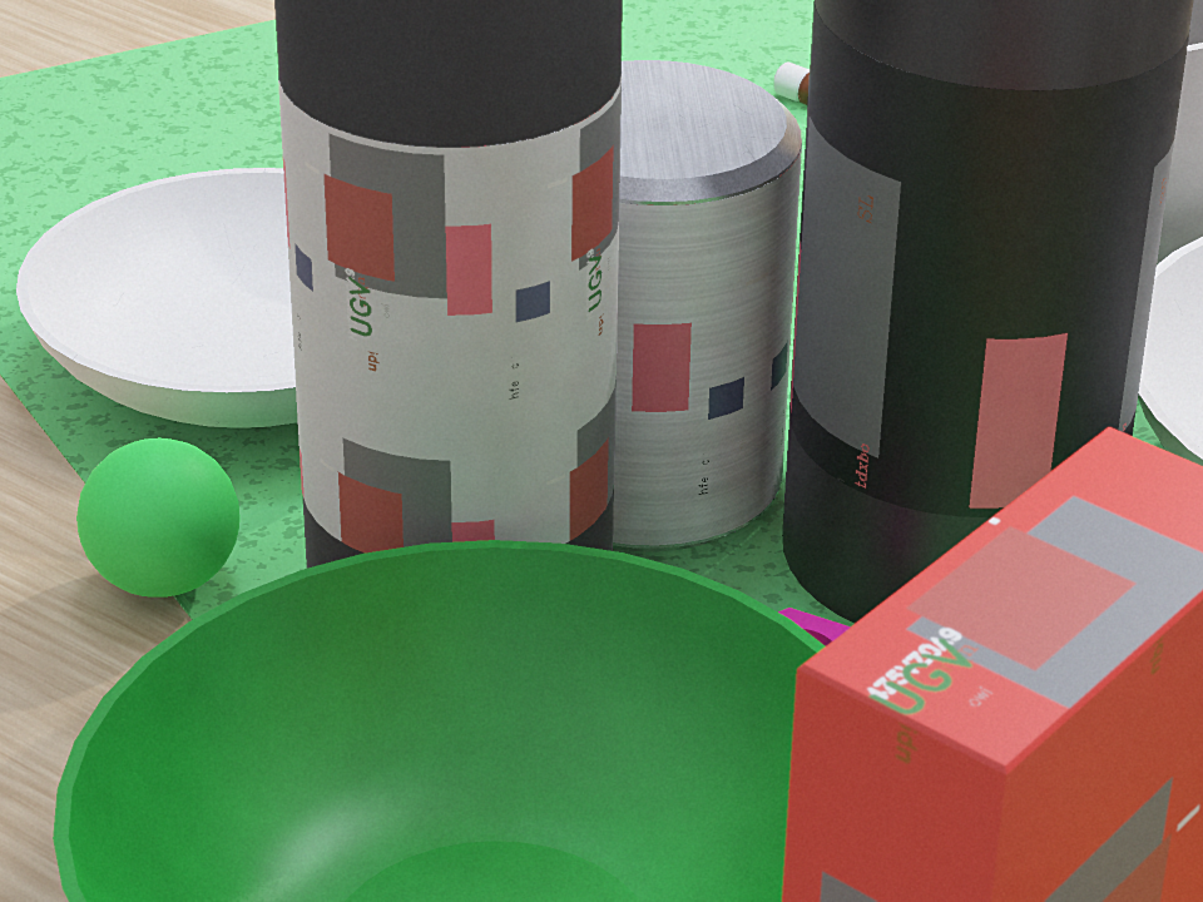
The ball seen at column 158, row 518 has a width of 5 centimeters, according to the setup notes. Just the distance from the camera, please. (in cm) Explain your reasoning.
True span = 5.0 cm (given)
Edges: (77, 518), (238, 518)
Span in the image = 238 − 77 = 161 px
Focal length ≈ 2760 px
Distance = focal length × true span / span in the image = 2760 × 5.0 / 161 = 85.7 cm
